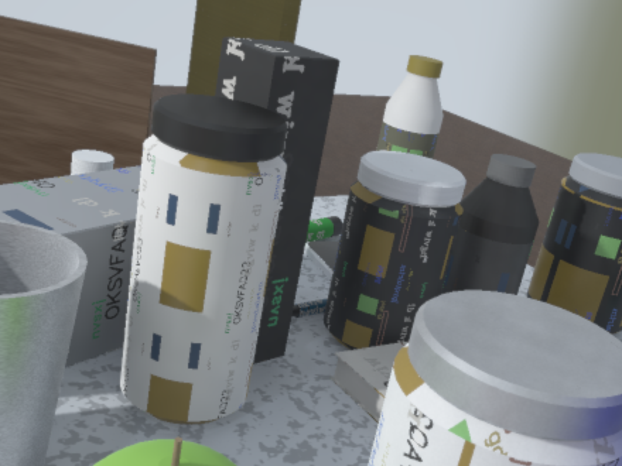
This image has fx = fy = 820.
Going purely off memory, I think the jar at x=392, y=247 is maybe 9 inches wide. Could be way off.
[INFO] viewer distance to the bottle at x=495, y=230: 20.9 inches
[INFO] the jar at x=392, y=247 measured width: 2.5 inches
